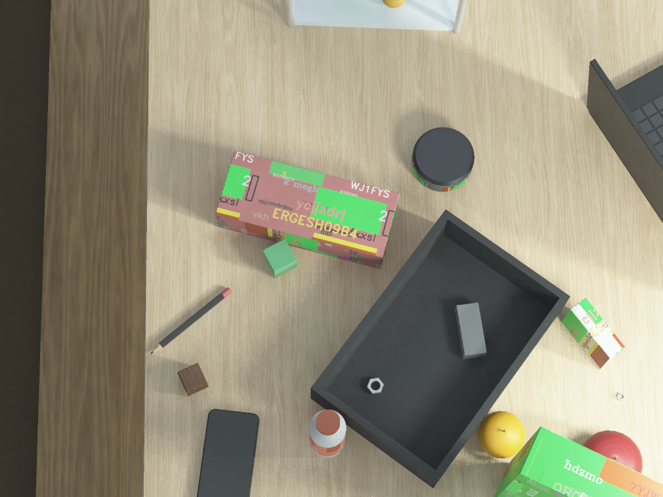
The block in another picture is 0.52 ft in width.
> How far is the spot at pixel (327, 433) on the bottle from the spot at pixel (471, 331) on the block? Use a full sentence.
The direct distance between the spot at pixel (327, 433) on the bottle and the spot at pixel (471, 331) on the block works out to 0.9 ft.
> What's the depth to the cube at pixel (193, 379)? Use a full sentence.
The distance between the lens and the cube at pixel (193, 379) is 6.6 ft.
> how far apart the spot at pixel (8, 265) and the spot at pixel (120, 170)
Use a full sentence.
Measured point to point, the spot at pixel (8, 265) and the spot at pixel (120, 170) are 1.4 ft apart.
